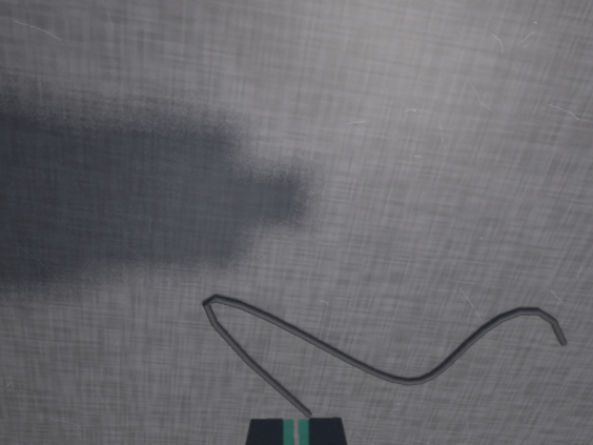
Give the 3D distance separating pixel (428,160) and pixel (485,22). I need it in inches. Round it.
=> 2in
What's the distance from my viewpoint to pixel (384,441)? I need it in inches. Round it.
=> 12in
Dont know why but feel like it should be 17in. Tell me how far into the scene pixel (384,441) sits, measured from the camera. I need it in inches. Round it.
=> 12in
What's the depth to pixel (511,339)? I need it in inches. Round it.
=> 11in
